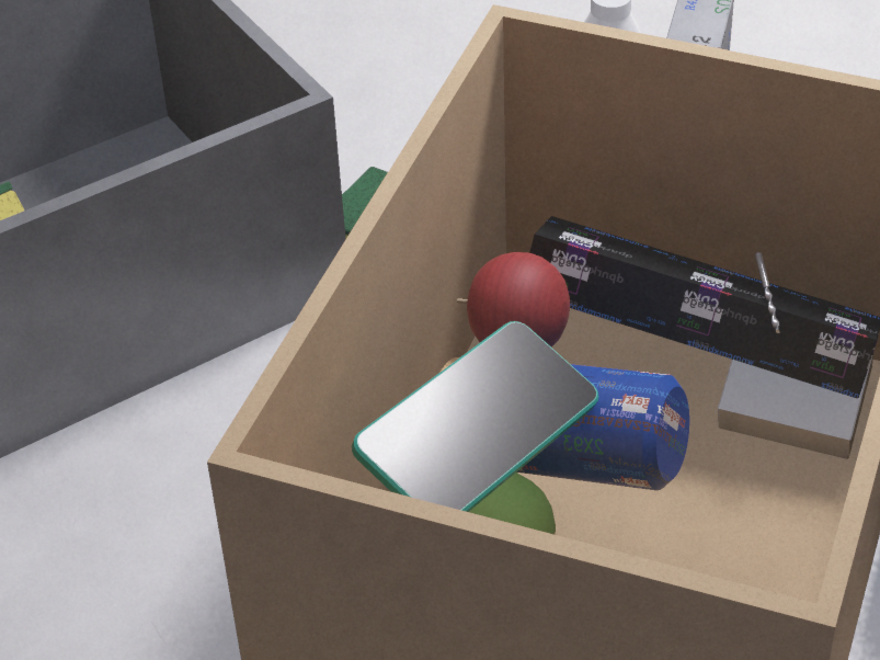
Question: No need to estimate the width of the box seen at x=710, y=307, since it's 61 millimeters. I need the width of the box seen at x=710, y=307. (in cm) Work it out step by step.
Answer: Real span = 6.1 cm, as given
So the width is 6.1 cm.
